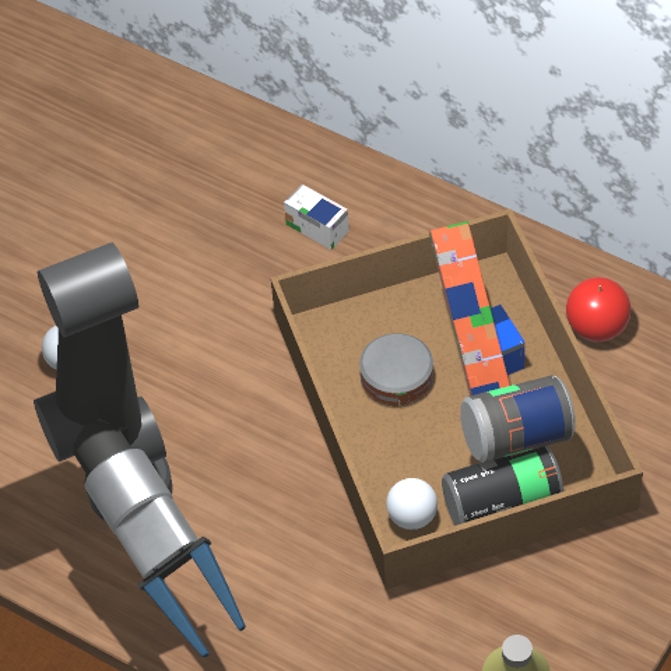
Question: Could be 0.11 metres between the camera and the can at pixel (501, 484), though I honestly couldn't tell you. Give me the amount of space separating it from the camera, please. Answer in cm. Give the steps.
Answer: Actual size ~ 12.9 cm
Edges: (445, 501), (557, 466)
Apparent size = sqrt((557 - 445)**2 + (501 - 466)**2) = 117 px
Focal length ~ 2310 px
Depth = focal length * actual size / apparent size = 2310 * 12.9 / 117 = 254.7 cm
